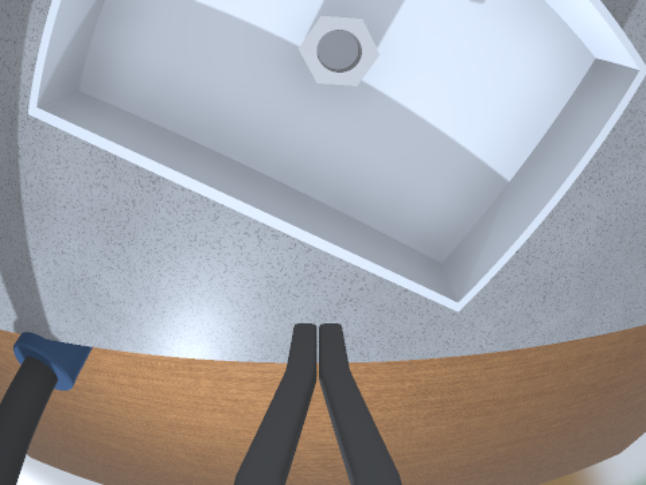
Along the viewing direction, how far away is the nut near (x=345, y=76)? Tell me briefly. Its depth is about 14.7 centimeters.
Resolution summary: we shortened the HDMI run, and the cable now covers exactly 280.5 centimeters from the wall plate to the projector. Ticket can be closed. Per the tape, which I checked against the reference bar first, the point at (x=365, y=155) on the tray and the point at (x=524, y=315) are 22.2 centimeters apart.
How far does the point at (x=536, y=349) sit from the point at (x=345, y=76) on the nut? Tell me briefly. I get 183.6 centimeters.
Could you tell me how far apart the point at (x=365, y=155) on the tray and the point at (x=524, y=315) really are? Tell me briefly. I'll go with the given 22.2 centimeters.
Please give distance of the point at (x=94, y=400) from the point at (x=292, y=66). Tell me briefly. It comes to 255.3 centimeters.
